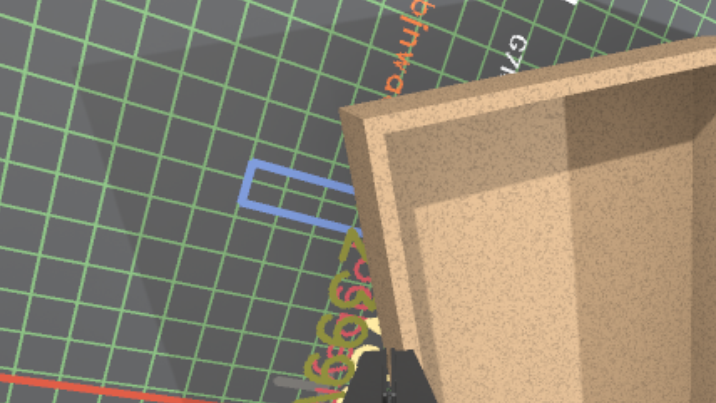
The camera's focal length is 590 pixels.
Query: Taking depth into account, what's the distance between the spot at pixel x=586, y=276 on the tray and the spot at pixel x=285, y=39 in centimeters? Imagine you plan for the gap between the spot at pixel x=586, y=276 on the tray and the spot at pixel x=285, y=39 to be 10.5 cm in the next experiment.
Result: around 16.6 cm
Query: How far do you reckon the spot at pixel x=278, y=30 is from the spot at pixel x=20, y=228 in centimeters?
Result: around 11.1 cm
